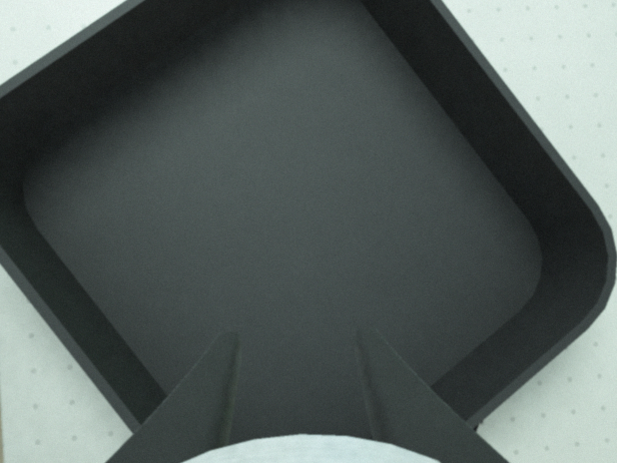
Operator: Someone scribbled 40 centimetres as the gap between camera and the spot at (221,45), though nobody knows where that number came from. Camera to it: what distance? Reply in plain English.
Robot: The range from the camera to the spot at (221,45) is 34.5 centimetres.
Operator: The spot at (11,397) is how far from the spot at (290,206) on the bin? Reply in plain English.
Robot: From the spot at (290,206) on the bin to the spot at (11,397) it is 21.1 centimetres.
